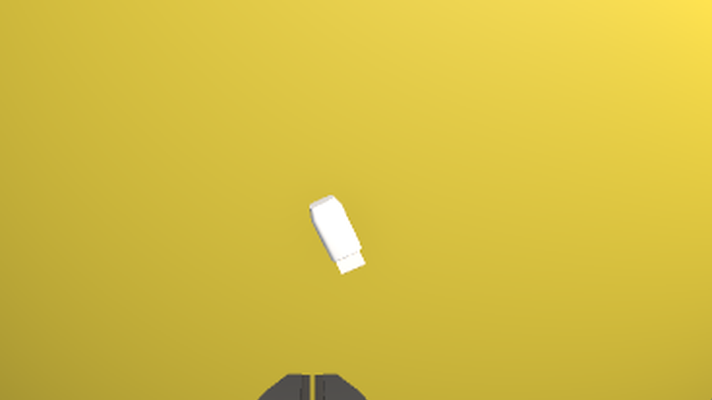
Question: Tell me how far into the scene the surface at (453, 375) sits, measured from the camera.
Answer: Around 24.7 centimeters.

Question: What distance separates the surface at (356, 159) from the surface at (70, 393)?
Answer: Around 27.3 centimeters.

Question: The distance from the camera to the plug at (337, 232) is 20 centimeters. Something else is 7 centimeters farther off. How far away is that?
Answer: 27 centimeters.

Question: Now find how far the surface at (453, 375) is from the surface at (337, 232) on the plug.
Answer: Around 13.3 centimeters.

